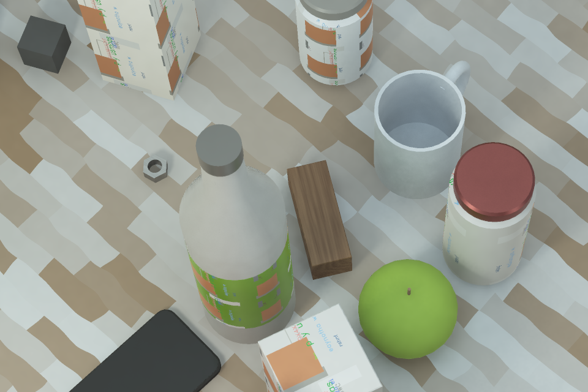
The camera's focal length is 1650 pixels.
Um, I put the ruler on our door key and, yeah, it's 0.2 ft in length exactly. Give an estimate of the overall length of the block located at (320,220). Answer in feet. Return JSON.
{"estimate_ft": 0.3}

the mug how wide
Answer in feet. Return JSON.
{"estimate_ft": 0.2}

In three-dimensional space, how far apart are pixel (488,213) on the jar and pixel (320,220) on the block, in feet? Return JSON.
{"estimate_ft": 0.6}

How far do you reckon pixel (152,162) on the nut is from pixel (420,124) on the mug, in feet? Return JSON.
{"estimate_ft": 0.8}

